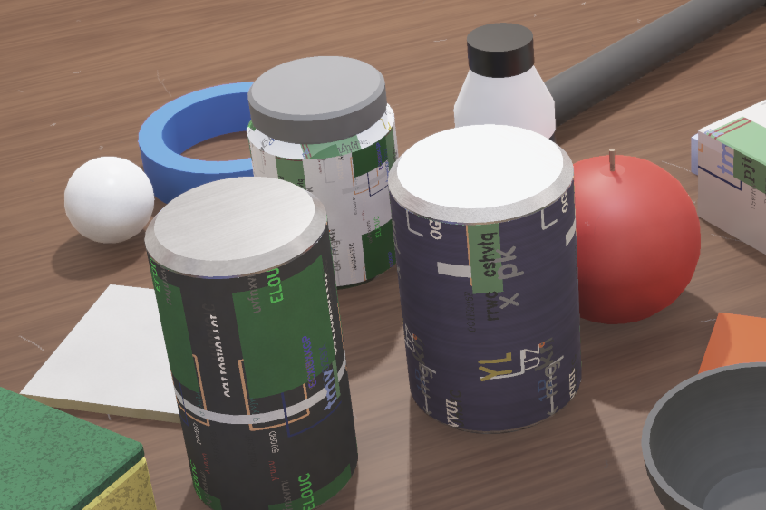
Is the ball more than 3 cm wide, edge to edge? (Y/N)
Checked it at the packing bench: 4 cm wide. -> Y.
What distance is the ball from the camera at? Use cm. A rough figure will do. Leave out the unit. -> 76
